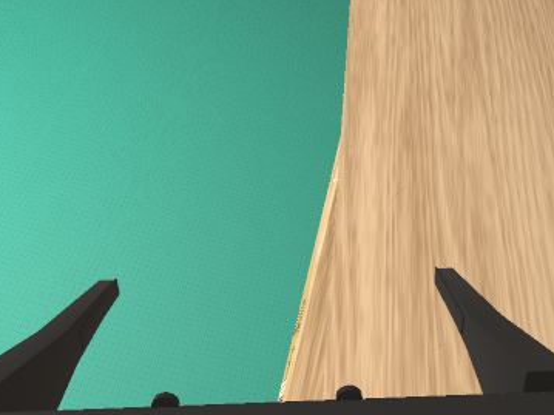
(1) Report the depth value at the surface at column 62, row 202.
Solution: around 44.7 in
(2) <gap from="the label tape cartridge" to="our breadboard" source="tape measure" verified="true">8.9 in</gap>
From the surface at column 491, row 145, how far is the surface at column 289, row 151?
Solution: around 38.7 in
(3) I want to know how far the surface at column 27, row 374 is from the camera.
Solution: around 4.2 in
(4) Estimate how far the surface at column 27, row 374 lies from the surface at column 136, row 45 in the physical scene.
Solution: around 56.2 in
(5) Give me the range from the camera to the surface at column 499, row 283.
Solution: around 9.9 in
